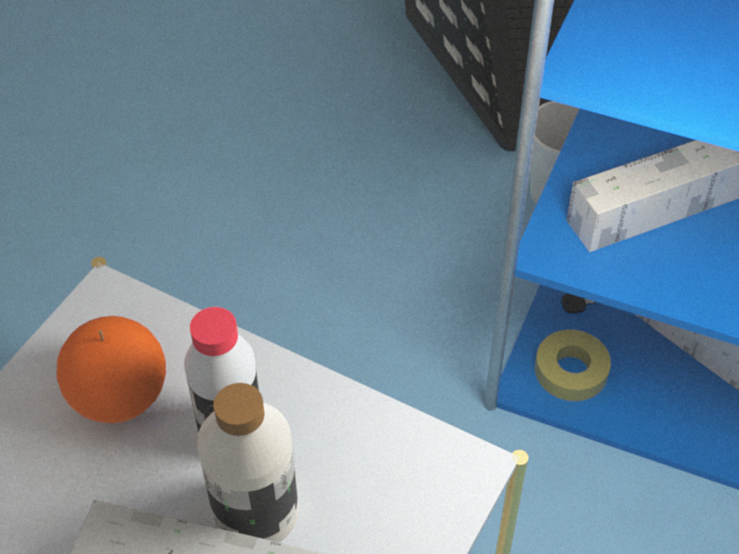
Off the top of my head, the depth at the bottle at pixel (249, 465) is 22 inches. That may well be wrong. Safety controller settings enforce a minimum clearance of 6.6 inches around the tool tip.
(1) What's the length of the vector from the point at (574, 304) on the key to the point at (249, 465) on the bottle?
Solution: roughly 21.1 inches
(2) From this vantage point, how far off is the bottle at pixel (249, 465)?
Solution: 29.3 inches.
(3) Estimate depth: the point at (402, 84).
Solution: 55.6 inches, roughly.
